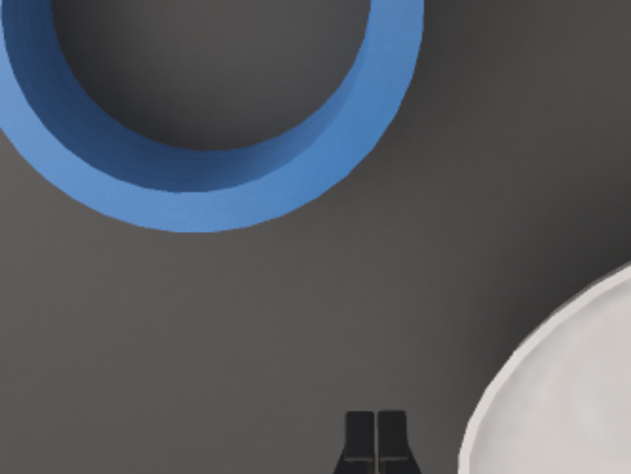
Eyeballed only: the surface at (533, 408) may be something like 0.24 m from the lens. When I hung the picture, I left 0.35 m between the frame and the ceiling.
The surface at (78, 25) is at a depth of 0.143 m.
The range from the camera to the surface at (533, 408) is 0.183 m.
